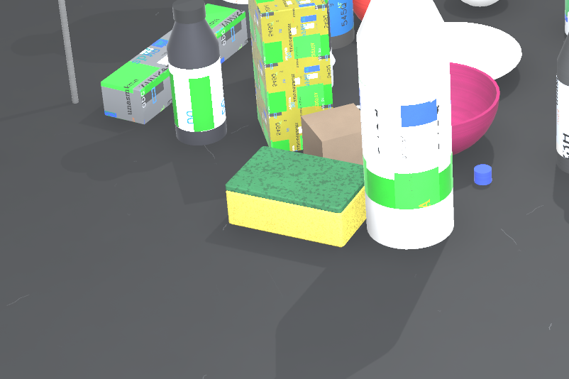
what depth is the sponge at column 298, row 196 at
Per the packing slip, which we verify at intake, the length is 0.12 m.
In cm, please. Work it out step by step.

True size ≈ 12.0 cm (from the question)
Endpoints: (227, 182), (365, 208)
Size in the image = √((365 − 227)² + (208 − 182)²) = 140 px
Focal length ≈ 1770 px
Depth = focal length × true size / size in the image = 1770 × 12.0 / 140 = 151.7 cm
